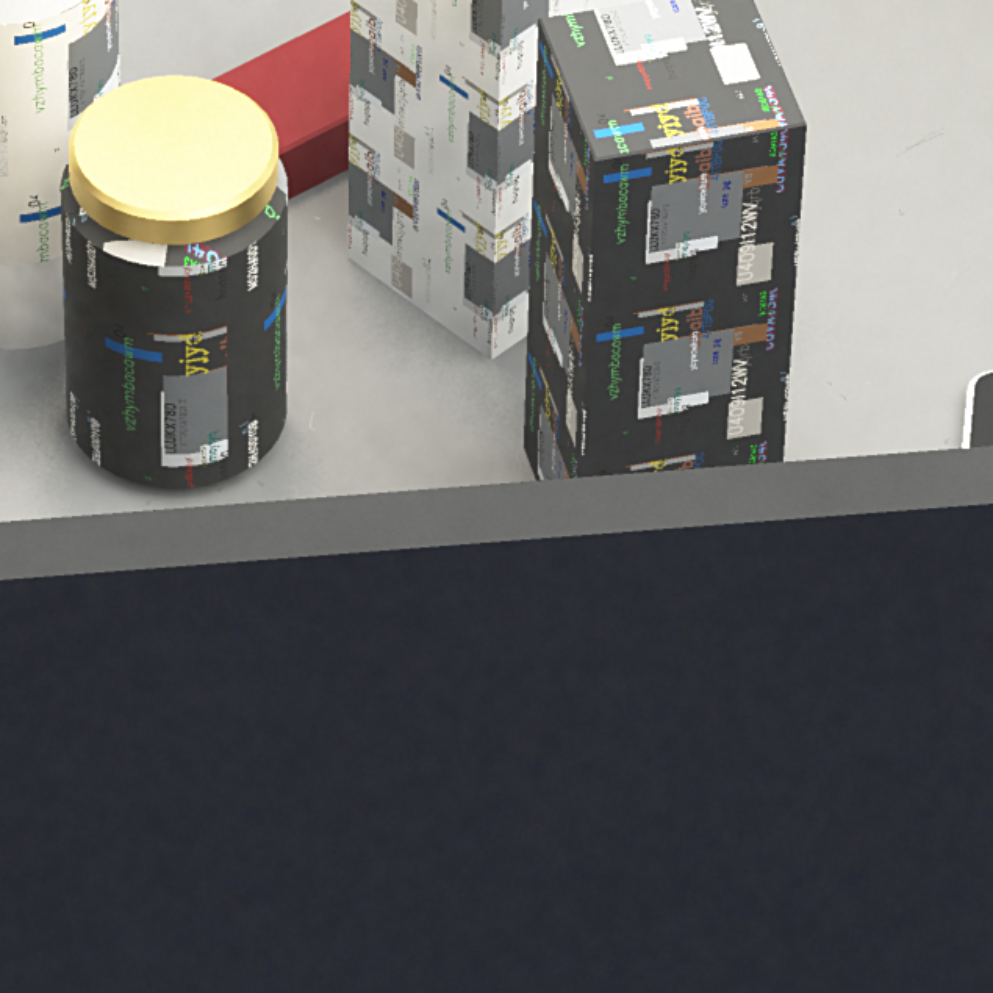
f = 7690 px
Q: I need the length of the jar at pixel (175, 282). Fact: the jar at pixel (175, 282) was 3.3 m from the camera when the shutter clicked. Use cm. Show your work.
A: Depth = 330.0 cm (your figure)
Opposite edges: (174, 77), (174, 487)
Size in the image = 487 - 77 = 410 px
Real size = depth * size in the image / focal length = 330.0 * 410 / 7690 = 17.6 cm
